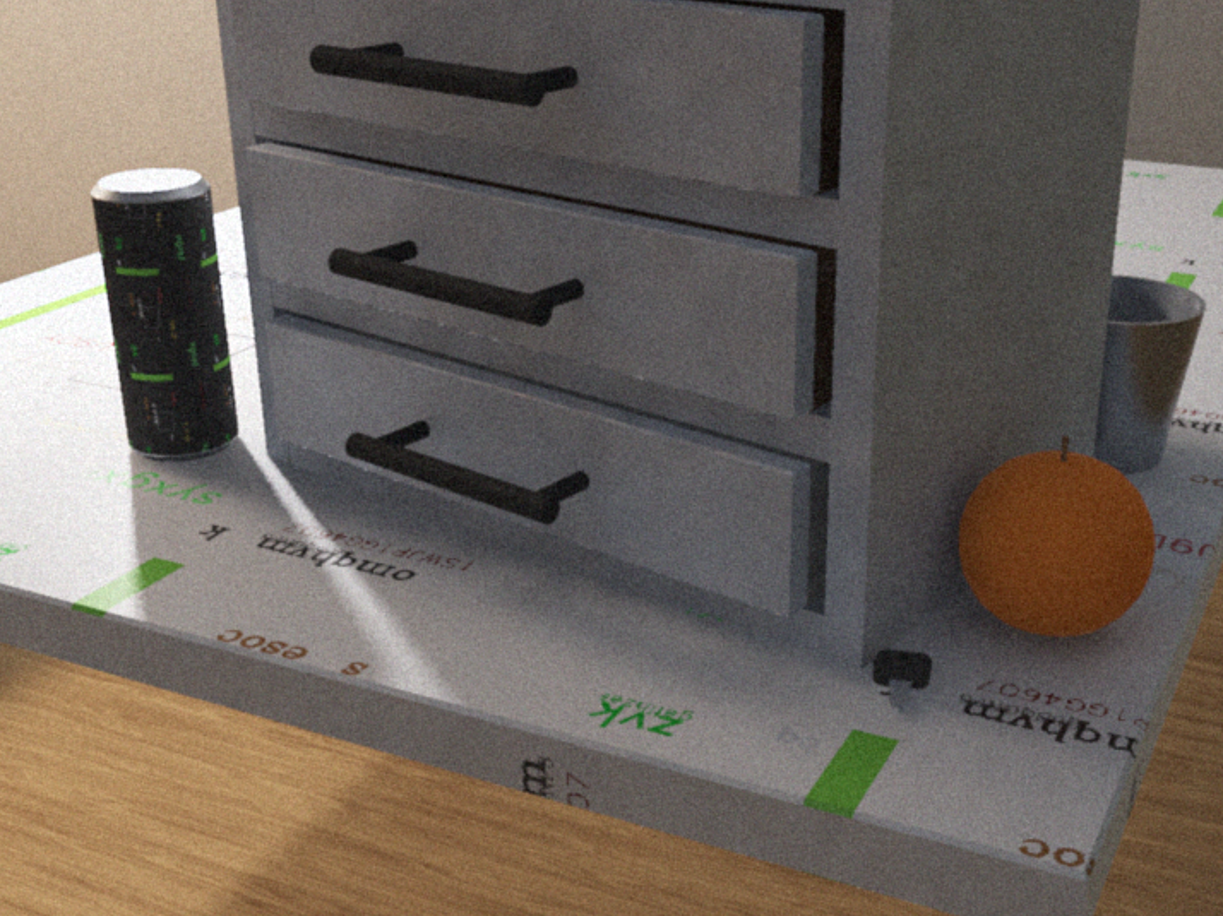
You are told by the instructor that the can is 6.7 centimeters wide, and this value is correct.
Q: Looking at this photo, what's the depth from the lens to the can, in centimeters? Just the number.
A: 97.7
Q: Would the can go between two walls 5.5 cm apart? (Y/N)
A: N
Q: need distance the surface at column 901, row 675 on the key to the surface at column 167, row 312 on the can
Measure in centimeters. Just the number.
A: 51.5
